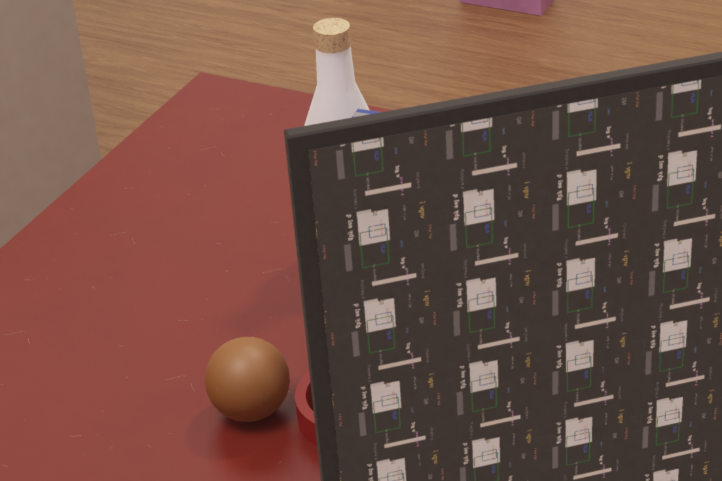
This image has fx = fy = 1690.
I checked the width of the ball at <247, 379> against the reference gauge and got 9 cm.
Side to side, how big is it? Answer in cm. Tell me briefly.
Width-wise, the ball at <247, 379> comes in at 9 centimeters.
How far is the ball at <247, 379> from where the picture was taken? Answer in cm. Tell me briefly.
The ball at <247, 379> has a depth from the camera of 179 centimeters.
